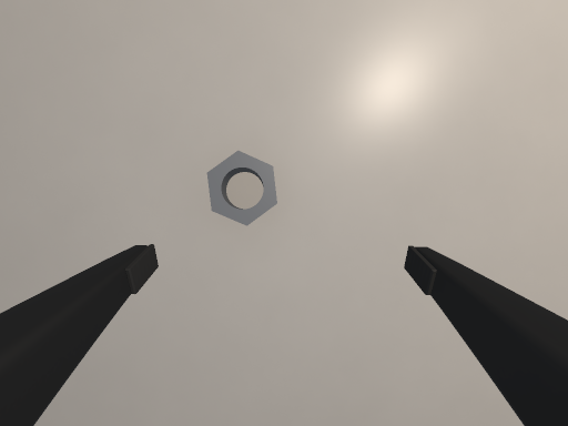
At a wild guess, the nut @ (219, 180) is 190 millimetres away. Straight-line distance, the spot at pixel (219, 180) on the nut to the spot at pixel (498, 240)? 201 millimetres
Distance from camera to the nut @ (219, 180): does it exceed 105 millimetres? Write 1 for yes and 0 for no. 1
